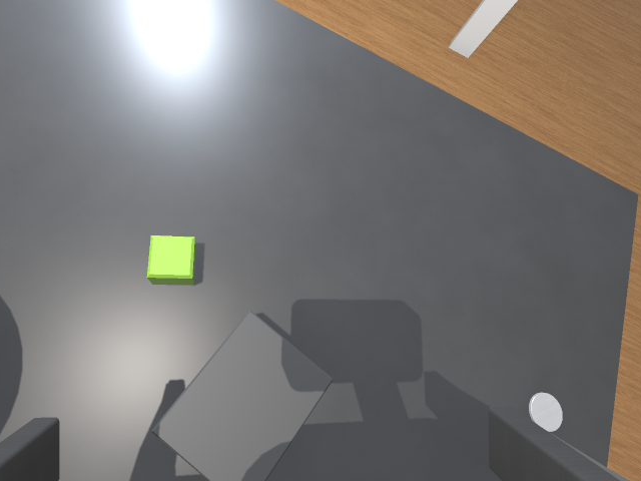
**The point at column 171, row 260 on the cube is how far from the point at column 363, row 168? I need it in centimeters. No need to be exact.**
about 14cm

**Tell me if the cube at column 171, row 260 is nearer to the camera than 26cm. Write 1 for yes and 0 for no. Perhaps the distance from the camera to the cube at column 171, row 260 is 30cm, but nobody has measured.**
1

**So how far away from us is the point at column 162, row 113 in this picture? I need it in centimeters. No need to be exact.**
about 23cm

